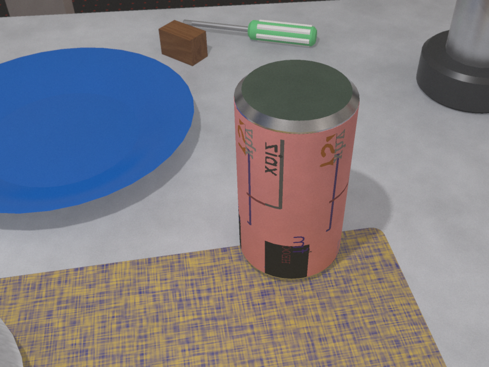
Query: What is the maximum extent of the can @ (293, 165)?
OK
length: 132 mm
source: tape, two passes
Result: 132 mm
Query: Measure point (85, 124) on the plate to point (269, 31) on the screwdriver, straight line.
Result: ~210 mm
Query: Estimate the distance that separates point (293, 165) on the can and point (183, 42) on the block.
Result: ~293 mm
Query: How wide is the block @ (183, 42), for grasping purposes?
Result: ~49 mm
